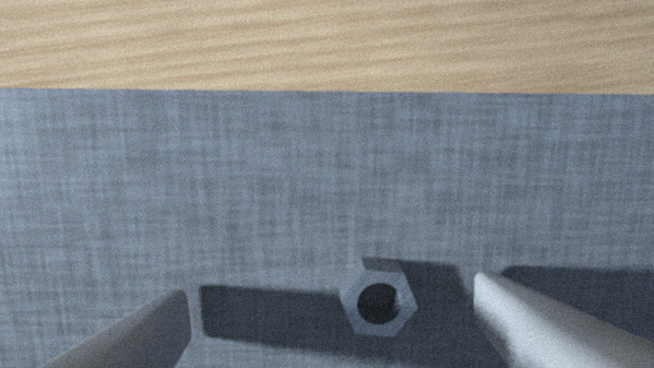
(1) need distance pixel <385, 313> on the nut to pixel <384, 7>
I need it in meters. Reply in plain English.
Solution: Estimated: 0.09 metres.
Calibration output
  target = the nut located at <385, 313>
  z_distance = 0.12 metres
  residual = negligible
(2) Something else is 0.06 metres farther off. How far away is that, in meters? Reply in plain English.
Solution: It works out to 0.18 metres.
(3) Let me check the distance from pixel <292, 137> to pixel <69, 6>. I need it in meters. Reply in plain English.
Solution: I get 0.07 metres.
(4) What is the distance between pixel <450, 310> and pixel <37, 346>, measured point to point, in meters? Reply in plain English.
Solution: Straight line: 0.12 metres.
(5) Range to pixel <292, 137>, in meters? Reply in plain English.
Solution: Depth: 0.12 metres.
